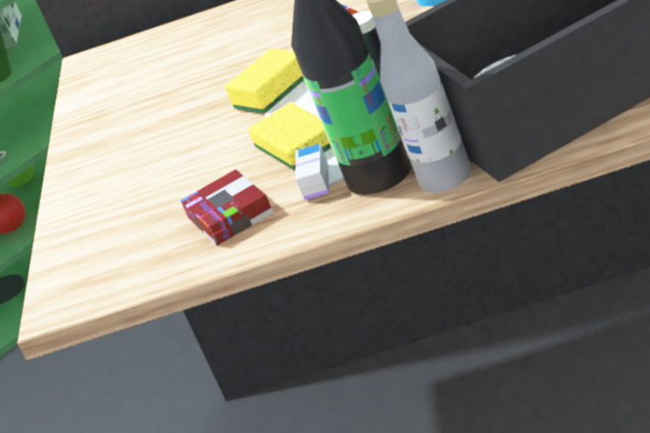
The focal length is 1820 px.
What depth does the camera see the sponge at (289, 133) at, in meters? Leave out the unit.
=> 2.12
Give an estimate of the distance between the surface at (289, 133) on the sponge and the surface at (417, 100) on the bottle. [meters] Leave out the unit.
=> 0.26
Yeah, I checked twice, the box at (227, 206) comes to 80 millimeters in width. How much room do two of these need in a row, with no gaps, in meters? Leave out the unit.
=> 0.16
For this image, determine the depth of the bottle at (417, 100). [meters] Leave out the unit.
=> 1.89
